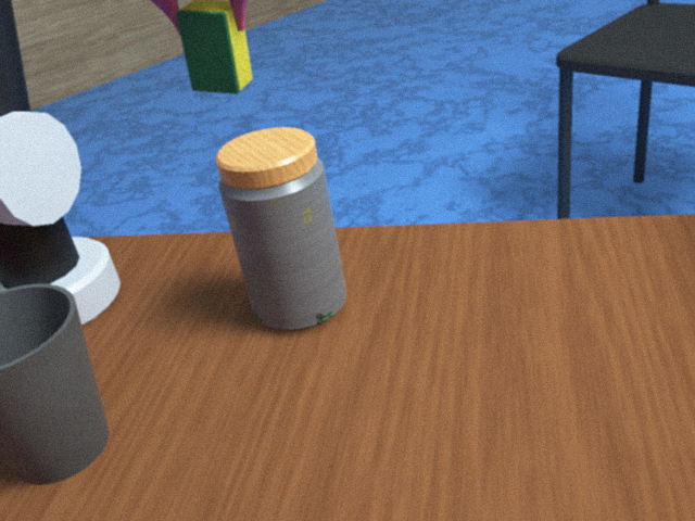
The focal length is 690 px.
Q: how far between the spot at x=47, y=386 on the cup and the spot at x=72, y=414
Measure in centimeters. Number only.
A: 3
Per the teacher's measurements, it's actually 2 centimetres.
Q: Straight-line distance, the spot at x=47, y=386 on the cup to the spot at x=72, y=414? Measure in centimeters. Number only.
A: 2
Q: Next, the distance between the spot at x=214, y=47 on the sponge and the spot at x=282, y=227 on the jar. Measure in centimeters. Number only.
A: 27
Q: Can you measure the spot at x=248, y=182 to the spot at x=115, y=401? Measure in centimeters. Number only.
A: 12
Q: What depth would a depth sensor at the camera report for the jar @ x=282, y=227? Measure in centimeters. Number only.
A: 31
